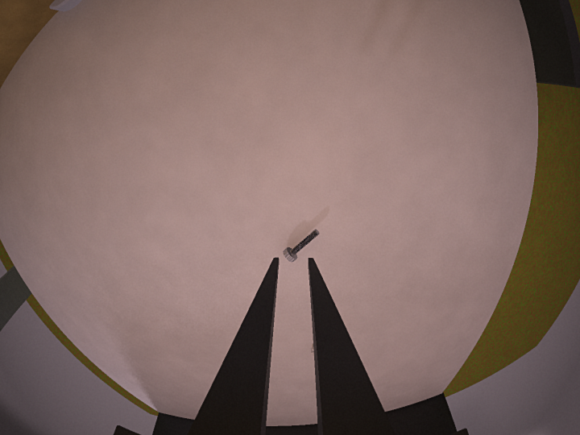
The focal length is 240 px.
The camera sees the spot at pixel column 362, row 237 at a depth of 22.3 cm.
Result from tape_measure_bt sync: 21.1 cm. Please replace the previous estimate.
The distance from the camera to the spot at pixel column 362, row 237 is 21.1 cm.
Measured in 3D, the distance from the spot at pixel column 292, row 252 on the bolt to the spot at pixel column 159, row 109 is 17 cm.
